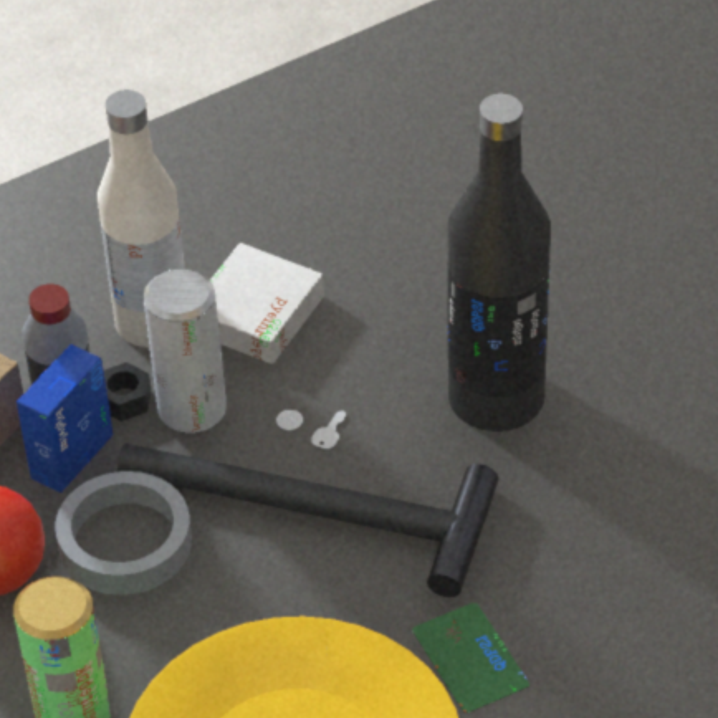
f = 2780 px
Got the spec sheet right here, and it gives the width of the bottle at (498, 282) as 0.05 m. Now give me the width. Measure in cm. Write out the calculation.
Physical size = 5.0 cm (from the question)
There's nothing to calculate: the width is 5.0 cm.
